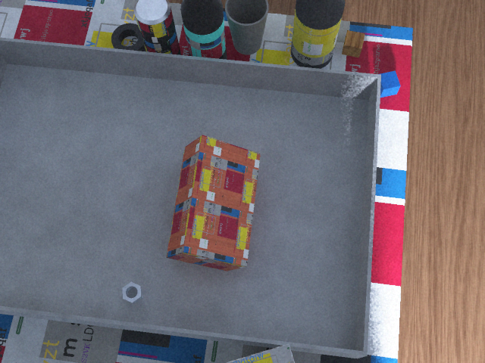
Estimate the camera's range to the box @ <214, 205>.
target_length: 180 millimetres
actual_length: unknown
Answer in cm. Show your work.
Physical span ≈ 17.4 cm
Opposite edges: (205, 266), (226, 143)
Span in the image = √((226 - 205)² + (266 - 143)²) = 125 px
Focal length ≈ 580 px
Distance from the camera = focal length · physical span / span in the image = 580 · 17.4 / 125 = 80.7 cm
